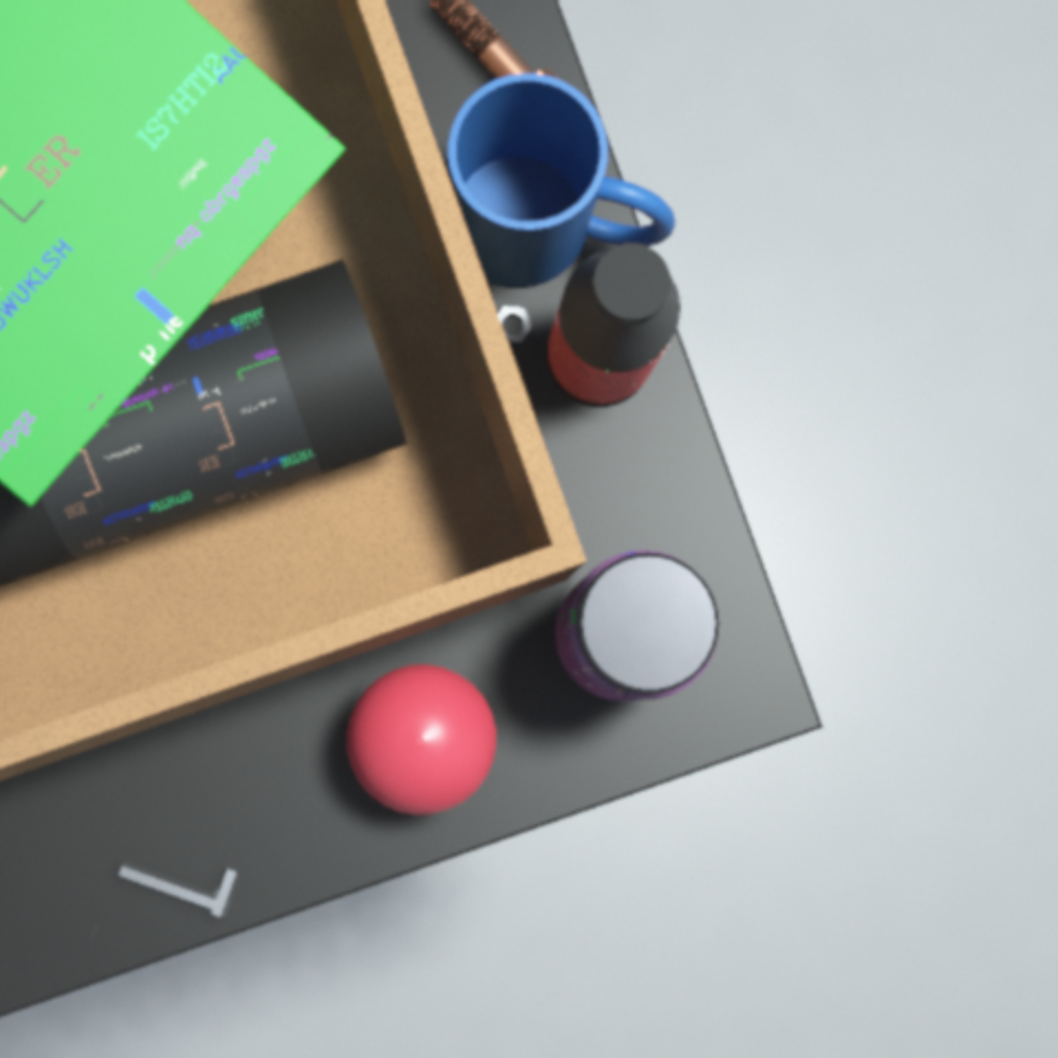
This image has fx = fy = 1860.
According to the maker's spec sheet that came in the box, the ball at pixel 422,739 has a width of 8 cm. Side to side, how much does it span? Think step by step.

Physical span ≈ 8.0 cm (from the question)
So the width is 8.0 cm.
